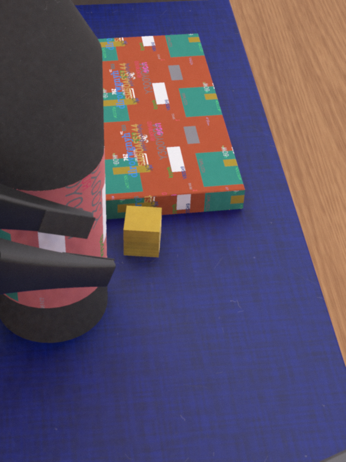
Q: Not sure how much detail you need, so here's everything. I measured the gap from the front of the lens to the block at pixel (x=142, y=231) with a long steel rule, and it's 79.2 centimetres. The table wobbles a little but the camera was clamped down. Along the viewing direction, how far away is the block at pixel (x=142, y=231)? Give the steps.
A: Depth = 79.2 cm (from the question)
No estimate is needed, so the answer is 79.2 cm.
